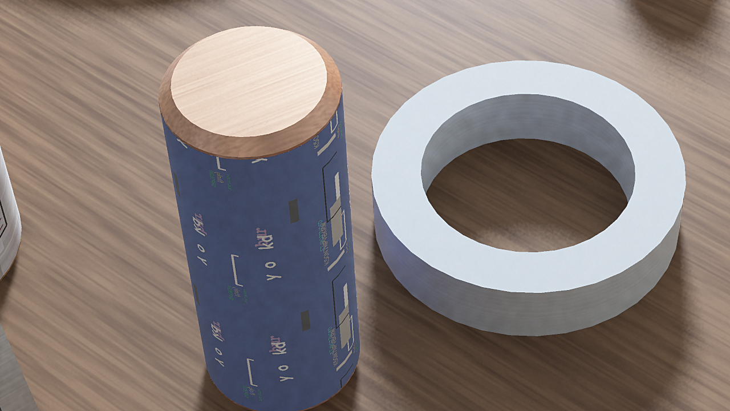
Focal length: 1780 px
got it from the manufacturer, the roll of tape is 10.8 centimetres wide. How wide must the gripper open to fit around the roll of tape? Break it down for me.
True size = 10.8 cm (your figure)
There's nothing to calculate: the width is 10.8 cm.
